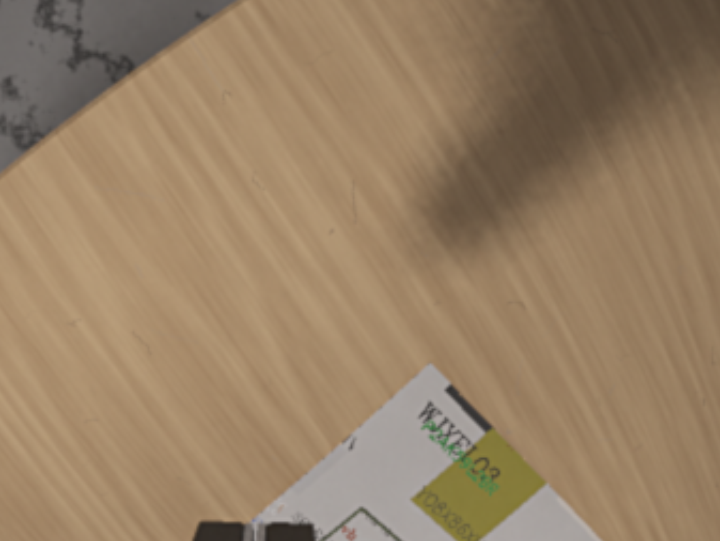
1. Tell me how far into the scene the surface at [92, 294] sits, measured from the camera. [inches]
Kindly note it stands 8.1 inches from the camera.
8.1
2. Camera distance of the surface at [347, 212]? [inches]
8.2
